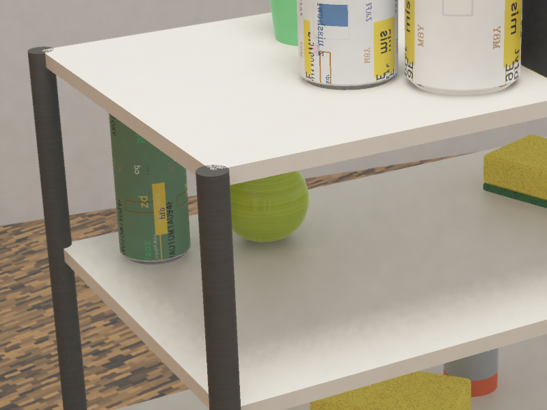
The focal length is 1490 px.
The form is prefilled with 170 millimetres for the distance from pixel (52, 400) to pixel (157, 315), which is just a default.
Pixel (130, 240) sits 1088 millimetres from the camera.
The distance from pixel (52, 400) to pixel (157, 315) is 2749 millimetres.
